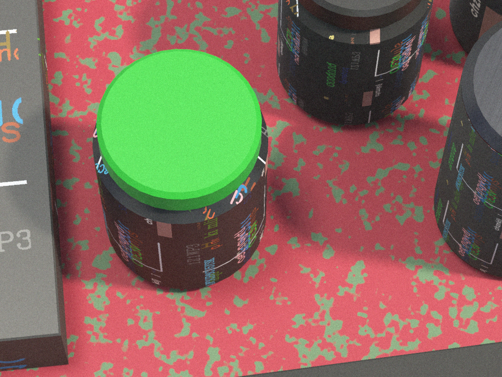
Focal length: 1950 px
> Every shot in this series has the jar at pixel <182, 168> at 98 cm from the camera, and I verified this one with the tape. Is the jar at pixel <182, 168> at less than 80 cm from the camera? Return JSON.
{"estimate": false}
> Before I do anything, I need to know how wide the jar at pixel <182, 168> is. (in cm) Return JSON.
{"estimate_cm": 9}
